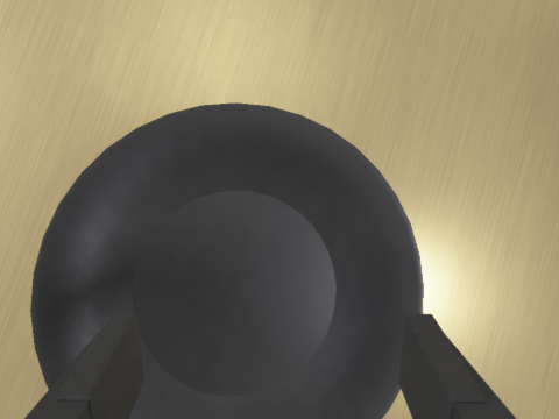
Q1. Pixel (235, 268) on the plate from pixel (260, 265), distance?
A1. 1.1 cm

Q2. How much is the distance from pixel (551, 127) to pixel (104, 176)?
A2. 22 cm

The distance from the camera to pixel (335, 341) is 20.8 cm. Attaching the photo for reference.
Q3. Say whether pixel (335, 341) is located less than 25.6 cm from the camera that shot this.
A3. yes

